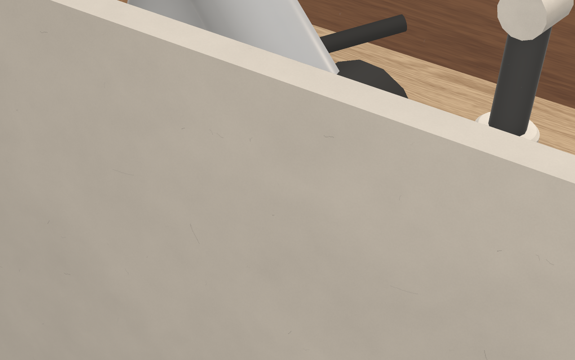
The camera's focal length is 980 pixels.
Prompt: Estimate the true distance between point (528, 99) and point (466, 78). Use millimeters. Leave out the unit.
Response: 200

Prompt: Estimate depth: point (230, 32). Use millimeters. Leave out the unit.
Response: 579

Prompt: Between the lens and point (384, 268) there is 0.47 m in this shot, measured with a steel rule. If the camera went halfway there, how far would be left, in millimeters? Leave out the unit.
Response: 235

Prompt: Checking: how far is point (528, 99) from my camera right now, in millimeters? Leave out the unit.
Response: 1057

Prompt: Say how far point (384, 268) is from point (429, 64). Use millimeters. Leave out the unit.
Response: 839

